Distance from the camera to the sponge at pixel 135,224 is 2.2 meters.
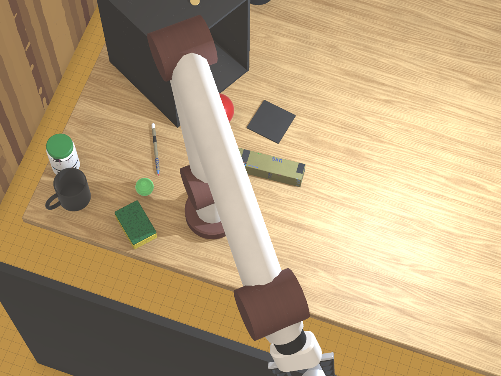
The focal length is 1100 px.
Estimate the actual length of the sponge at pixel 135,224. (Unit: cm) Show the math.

Distance from the camera = 220.0 cm (given)
Endpoints: (125, 206), (146, 242)
Size in the image = √((146 − 125)² + (242 − 206)²) = 42 px
True size = distance from the camera × size in the image ÷ focal length = 220.0 × 42 ÷ 1100 = 8.4 cm
